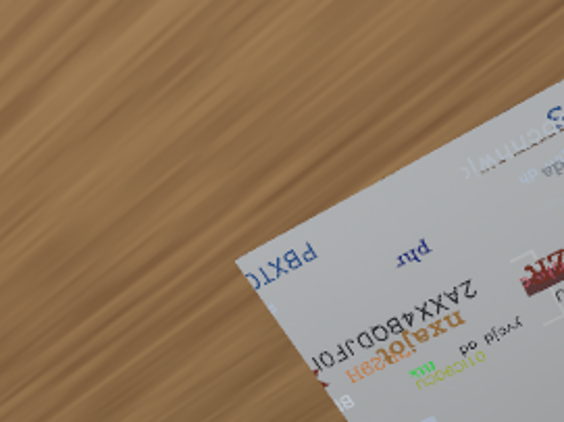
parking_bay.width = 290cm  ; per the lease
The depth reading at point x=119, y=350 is 20cm.
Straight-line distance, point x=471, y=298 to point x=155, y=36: 10cm.
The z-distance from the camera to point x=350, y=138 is 17cm.
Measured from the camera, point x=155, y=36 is 17cm away.
